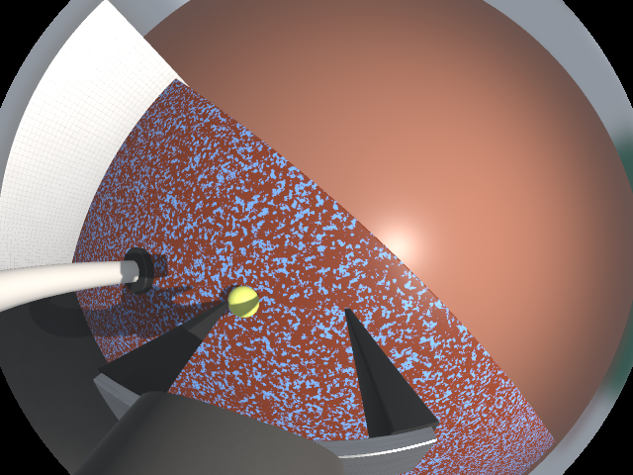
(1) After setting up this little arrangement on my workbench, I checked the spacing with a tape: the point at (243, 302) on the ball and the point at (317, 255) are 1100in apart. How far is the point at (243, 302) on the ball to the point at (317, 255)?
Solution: Roughly 4.4in. The 1100in figure must have the wrong number or unit.
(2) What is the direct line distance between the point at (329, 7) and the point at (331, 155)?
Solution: 64.4in
